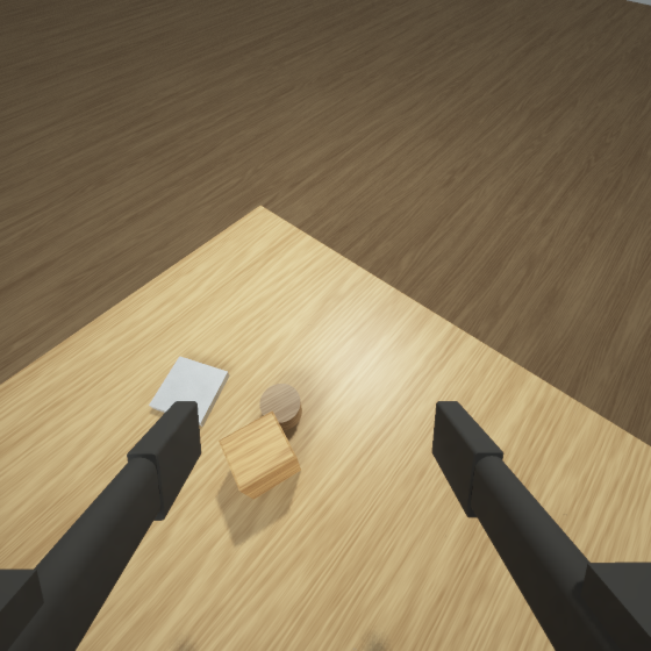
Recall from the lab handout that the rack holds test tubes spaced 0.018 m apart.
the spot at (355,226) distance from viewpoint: 1.408 m.
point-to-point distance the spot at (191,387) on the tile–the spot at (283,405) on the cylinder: 0.081 m.
